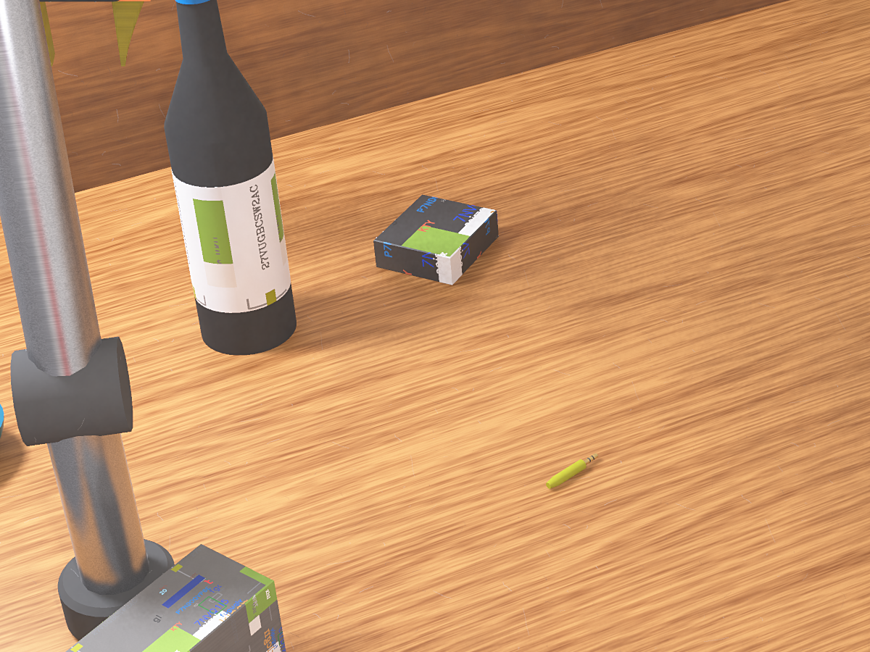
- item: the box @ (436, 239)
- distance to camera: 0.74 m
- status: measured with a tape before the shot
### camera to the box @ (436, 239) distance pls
0.74 m

